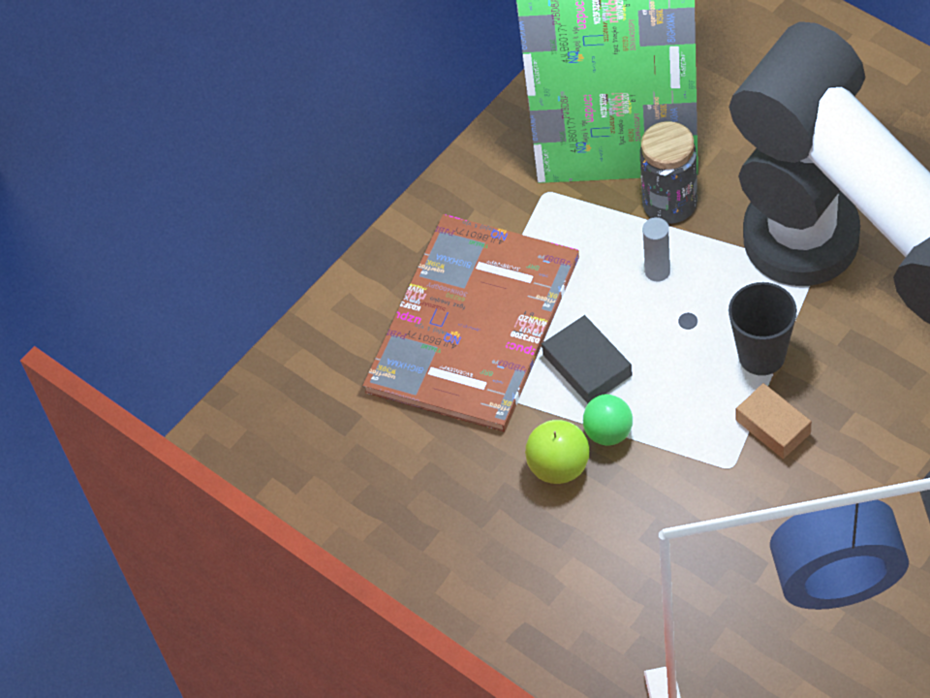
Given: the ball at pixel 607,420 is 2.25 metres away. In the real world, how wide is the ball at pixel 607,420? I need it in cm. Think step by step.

Distance from the camera ≈ 225.0 cm (as stated)
Endpoints: (582, 419), (633, 419)
Size in the image = 633 - 582 = 51 px
Focal length ≈ 2320 px
True size = distance from the camera × size in the image / focal length = 225.0 × 51 / 2320 = 4.9 cm
